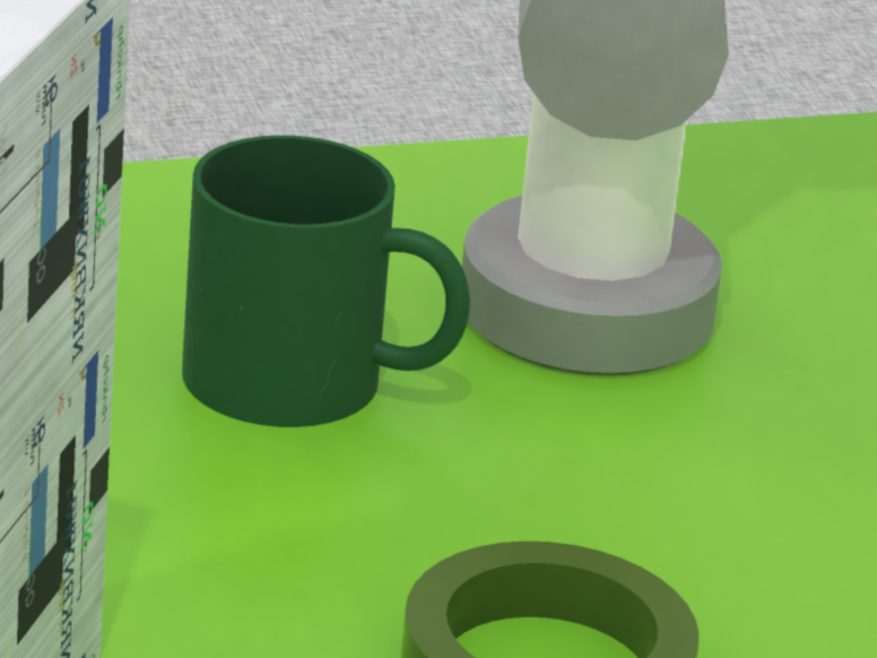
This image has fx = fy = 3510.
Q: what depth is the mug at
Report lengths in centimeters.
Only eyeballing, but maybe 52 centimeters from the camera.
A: 138
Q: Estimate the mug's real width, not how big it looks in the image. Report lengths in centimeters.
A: 11
